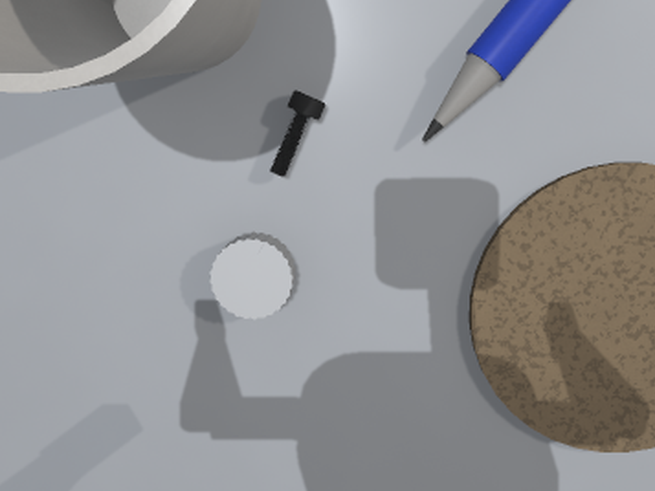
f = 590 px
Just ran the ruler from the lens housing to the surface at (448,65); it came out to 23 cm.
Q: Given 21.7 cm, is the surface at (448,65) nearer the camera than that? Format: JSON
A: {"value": false}
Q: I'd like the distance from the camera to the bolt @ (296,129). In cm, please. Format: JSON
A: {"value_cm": 22.8}
